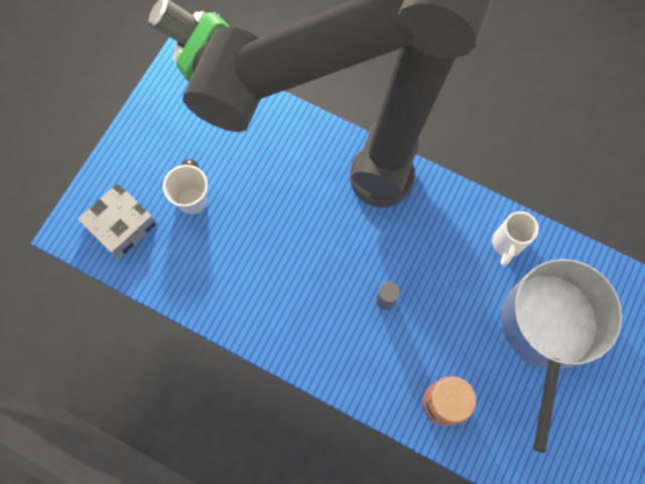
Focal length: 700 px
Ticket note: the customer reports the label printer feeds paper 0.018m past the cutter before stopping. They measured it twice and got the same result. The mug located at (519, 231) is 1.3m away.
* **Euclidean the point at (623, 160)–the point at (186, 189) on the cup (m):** 1.41
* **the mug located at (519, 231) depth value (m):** 1.3
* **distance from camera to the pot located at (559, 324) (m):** 1.26
